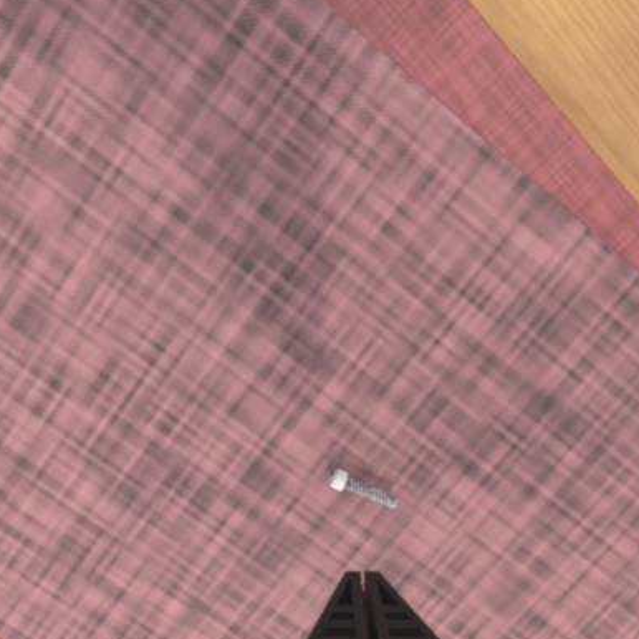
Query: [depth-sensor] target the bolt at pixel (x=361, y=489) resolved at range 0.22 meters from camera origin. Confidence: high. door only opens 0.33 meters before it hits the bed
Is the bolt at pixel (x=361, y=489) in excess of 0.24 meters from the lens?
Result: Nope.
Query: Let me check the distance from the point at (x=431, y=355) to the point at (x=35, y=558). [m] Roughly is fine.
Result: 0.26 meters.
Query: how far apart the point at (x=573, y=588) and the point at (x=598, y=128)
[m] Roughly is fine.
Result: 1.25 meters.
